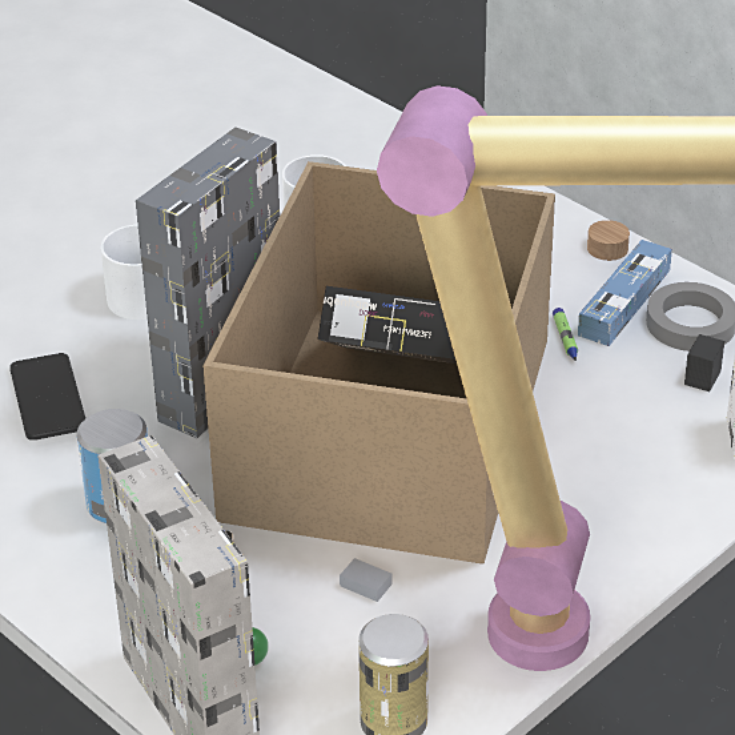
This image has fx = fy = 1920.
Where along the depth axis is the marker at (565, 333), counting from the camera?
Approximately 2.37 meters

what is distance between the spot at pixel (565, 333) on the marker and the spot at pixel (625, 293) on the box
Approximately 0.1 meters

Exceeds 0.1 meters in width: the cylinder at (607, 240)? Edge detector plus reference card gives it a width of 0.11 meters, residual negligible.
Yes

